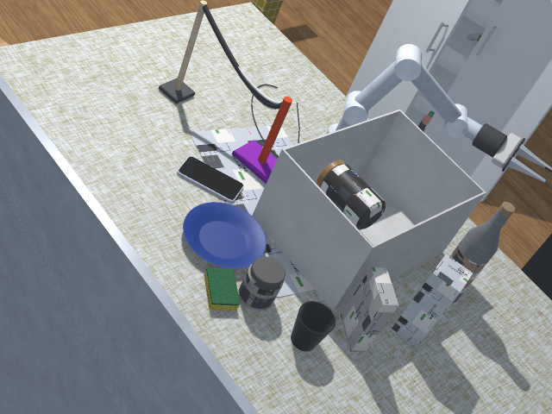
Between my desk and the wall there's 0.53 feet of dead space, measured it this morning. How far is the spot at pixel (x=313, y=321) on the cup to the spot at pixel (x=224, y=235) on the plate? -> 1 foot or so.
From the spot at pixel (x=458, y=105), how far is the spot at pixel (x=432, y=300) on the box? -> Close to 2.4 feet.
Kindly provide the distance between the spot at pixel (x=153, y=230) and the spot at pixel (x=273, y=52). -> Roughly 2.8 feet in a straight line.
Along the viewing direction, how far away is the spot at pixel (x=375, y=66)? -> That's 11.3 feet.
